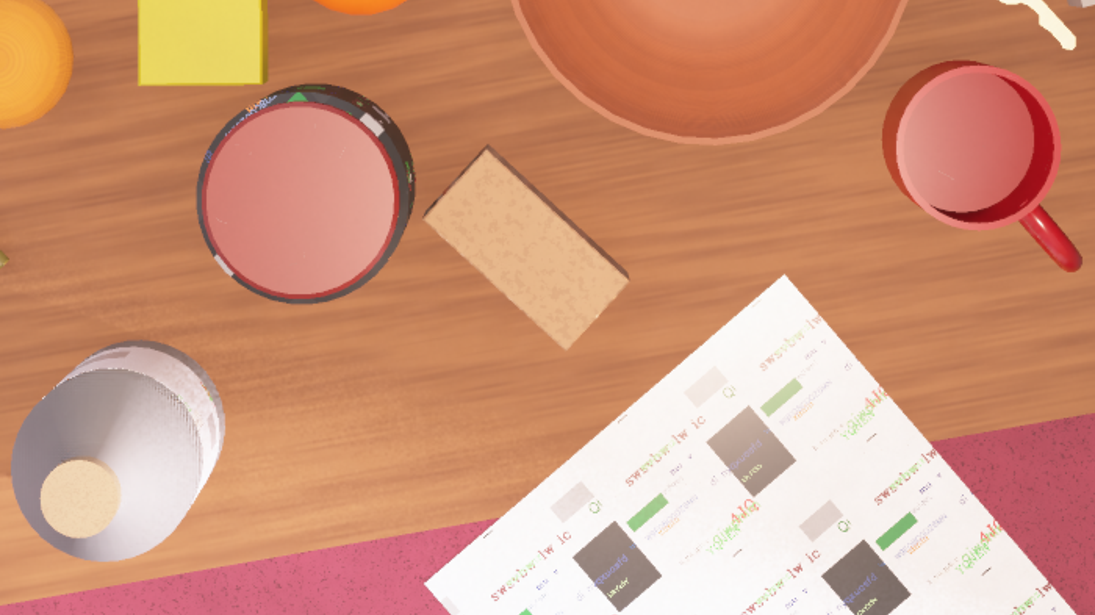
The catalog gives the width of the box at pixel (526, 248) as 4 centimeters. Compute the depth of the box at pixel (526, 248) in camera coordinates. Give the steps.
Actual size ≈ 4.0 cm (your figure)
Endpoints: (493, 284), (560, 210)
Size in the image = sqrt((560 - 493)^2 + (284 - 210)^2) = 100 px
Focal length ≈ 5250 px
Depth = focal length * actual size / size in the image = 5250 * 4.0 / 100 = 210.0 cm
